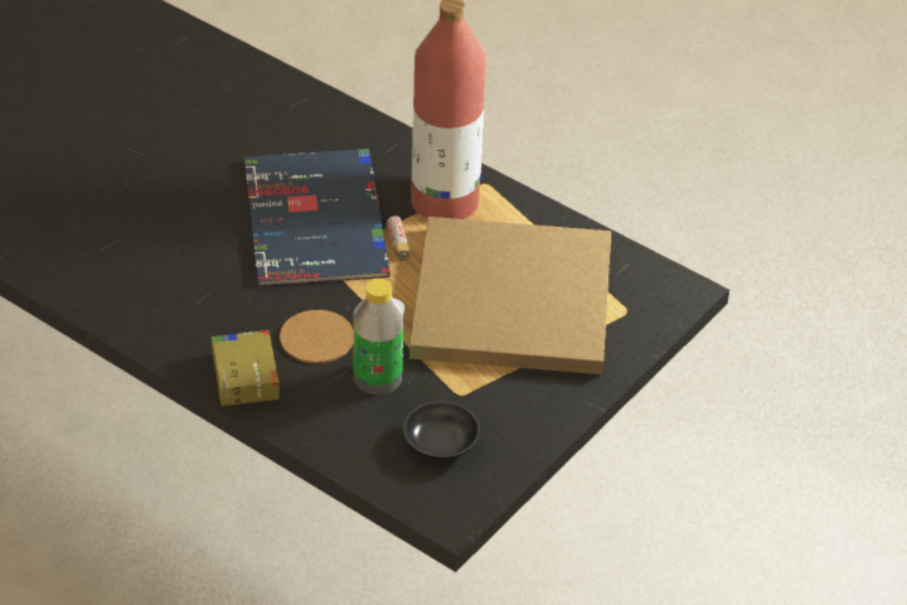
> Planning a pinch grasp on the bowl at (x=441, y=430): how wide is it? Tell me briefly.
Something like 9 cm.
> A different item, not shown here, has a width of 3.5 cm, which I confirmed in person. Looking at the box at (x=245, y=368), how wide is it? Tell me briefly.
The box at (x=245, y=368): about 7 cm.
